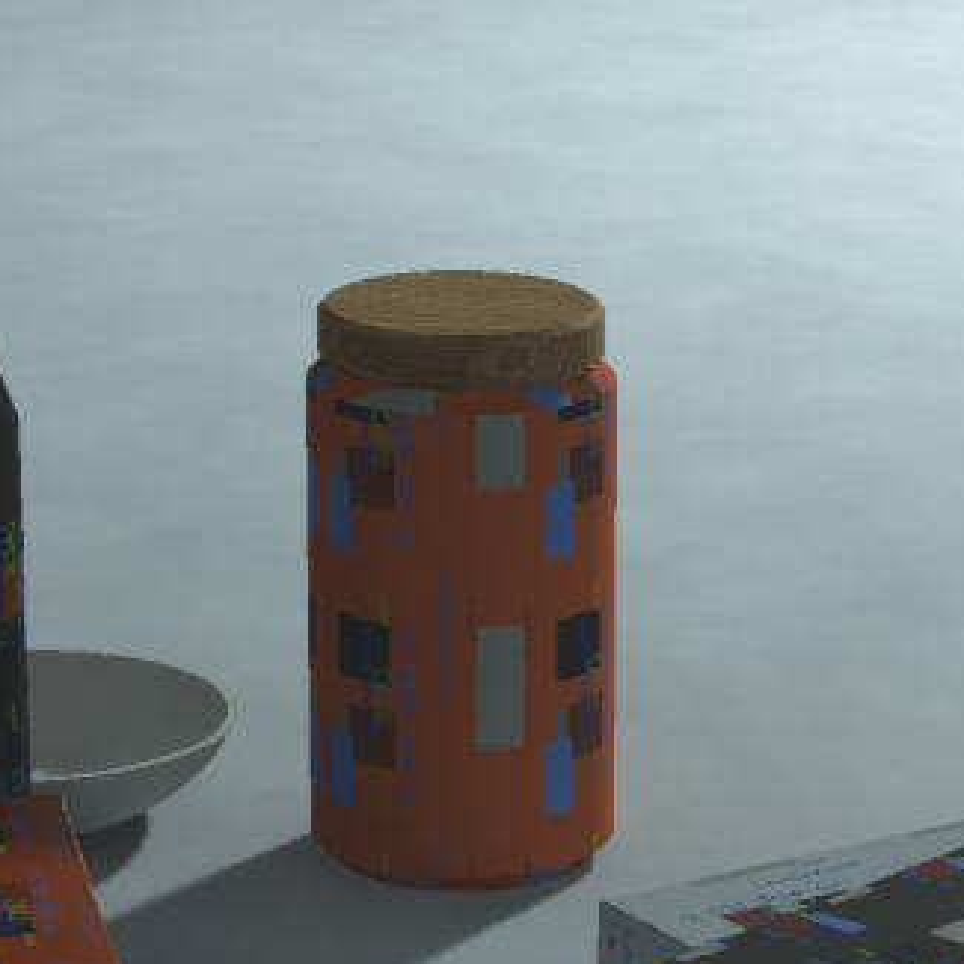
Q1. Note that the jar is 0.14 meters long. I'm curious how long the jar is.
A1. The overall length of the jar works out to 0.14 meters.

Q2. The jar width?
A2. The jar measures 0.07 meters across.

